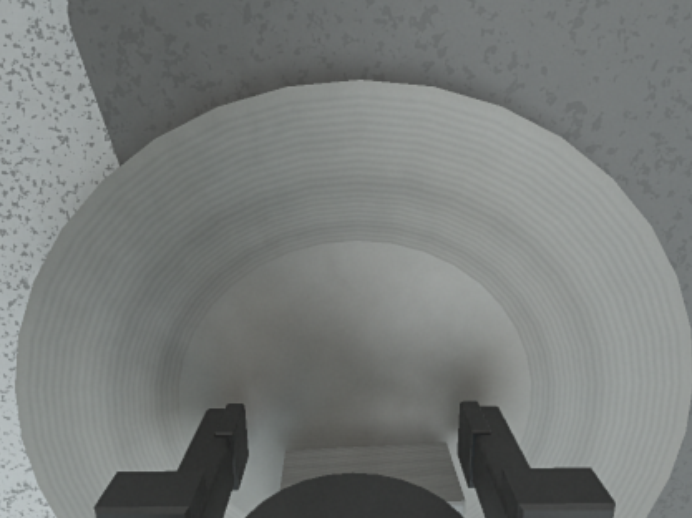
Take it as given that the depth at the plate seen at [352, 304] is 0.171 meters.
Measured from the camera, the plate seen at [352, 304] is 0.171 meters away.
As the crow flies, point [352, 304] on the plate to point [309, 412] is 0.046 meters.
